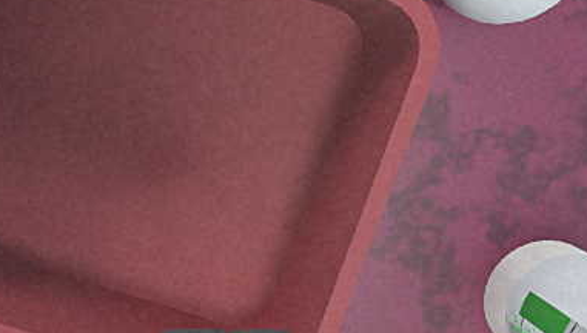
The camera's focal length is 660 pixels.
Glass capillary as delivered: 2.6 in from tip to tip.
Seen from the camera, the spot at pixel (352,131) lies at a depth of 8.4 in.
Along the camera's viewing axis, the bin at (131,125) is 8.5 in out.
